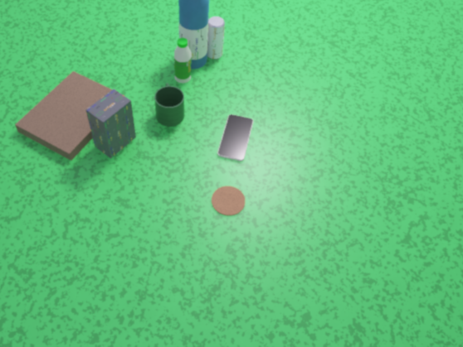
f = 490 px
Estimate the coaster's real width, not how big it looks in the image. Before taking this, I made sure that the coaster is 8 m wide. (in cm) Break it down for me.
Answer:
8 m can't be right, so I'll go by the picture.
Depth ≈ 126.0 cm
Edge pixels: (213, 193), (242, 207)
Size in pixels = √((242 − 213)² + (207 − 193)²) = 32 px
Real size = depth × size in pixels / focal length = 126.0 × 32 / 490 = 8.2 cm
